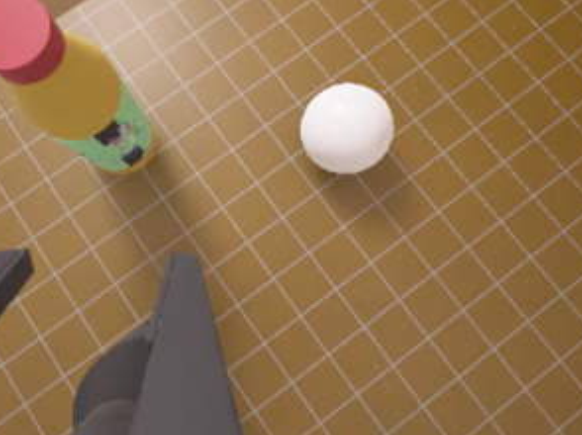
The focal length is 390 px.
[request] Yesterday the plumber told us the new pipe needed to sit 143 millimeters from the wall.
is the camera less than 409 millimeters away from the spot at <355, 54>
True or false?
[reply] true
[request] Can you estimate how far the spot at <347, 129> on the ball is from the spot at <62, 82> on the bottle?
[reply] 152 millimeters
